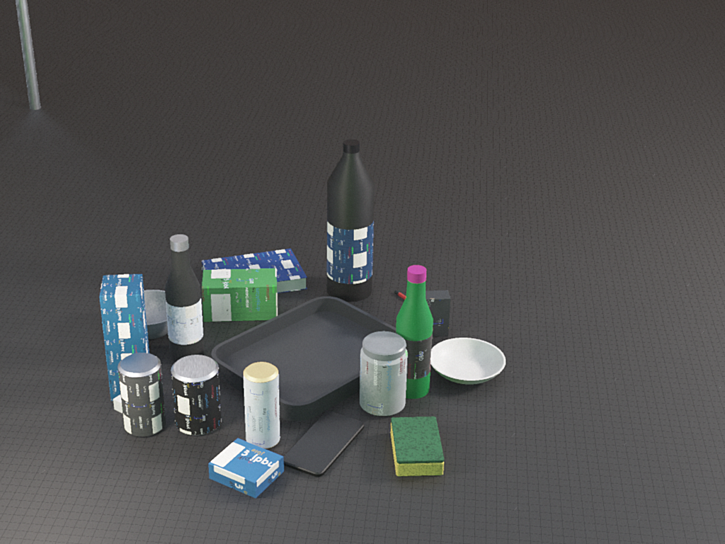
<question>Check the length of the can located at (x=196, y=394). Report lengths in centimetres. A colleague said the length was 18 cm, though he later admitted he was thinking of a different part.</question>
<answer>13 cm.</answer>
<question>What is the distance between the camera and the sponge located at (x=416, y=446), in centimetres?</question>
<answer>174 cm.</answer>
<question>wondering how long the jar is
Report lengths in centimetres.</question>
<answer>14 cm.</answer>
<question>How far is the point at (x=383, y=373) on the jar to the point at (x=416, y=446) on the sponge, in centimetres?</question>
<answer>14 cm.</answer>
